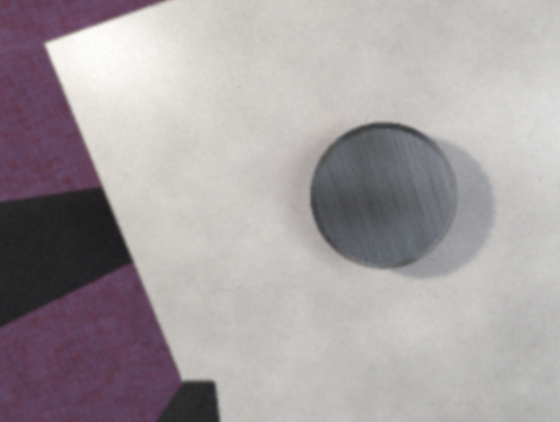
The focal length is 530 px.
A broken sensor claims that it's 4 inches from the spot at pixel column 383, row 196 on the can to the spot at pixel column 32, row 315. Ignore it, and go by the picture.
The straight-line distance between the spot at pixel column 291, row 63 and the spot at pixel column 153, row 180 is 4 inches.
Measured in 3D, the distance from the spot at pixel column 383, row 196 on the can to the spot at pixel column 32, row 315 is 39 inches.
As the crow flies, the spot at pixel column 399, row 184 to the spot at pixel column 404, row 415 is 6 inches.
